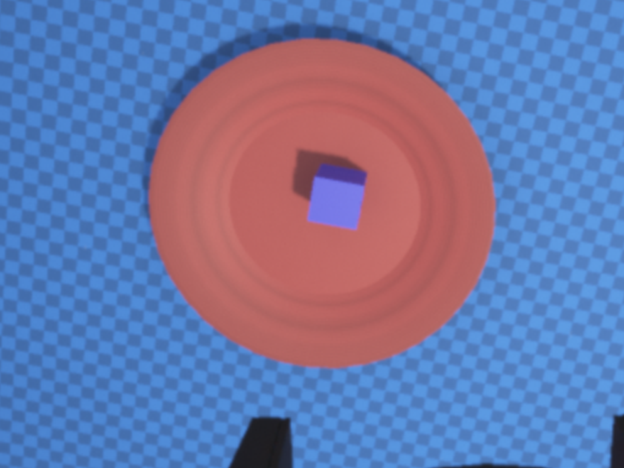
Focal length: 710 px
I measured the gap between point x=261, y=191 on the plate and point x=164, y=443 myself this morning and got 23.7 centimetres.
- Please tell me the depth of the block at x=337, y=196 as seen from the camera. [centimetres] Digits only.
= 48.1
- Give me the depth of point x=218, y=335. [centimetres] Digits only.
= 57.7
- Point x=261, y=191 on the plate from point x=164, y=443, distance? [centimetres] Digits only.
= 23.7
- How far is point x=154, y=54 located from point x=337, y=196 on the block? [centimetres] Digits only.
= 16.5
